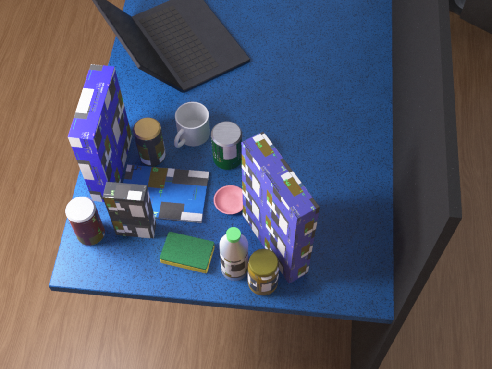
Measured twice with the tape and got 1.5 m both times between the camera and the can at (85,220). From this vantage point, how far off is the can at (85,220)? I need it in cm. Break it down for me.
Depth = 150.0 cm (your figure)
There's nothing to calculate: the depth is 150.0 cm.
